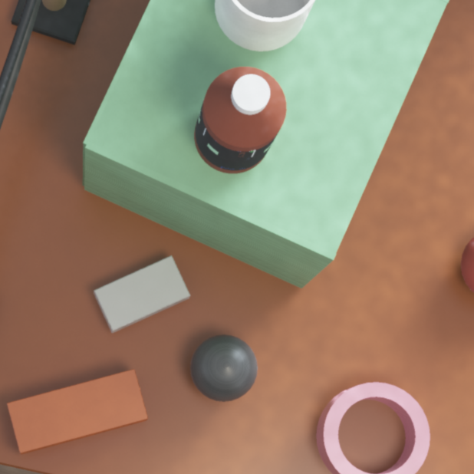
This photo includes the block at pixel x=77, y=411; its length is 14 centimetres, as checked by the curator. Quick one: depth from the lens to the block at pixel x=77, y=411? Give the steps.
True size ≈ 14.0 cm (as stated)
Edges: (14, 428), (141, 394)
Size in the image = √((141 − 14)² + (428 − 394)²) = 131 px
Focal length ≈ 1590 px
Depth = focal length × true size ÷ size in the image = 1590 × 14.0 ÷ 131 = 169.9 cm
